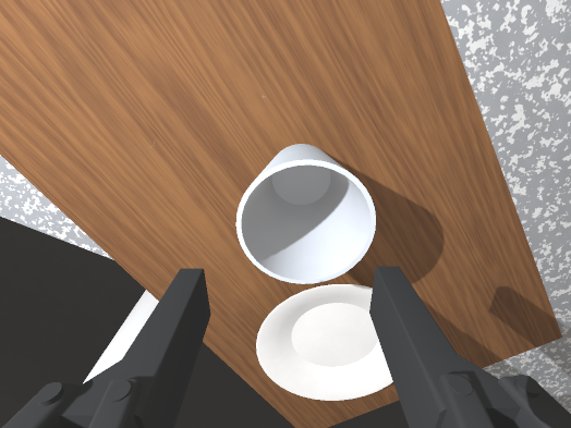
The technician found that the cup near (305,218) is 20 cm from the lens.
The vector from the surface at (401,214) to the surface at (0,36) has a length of 27.4 cm.
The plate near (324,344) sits 27.4 cm from the camera.
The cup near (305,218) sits 20 cm from the camera.
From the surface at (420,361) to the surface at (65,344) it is 155.5 cm.
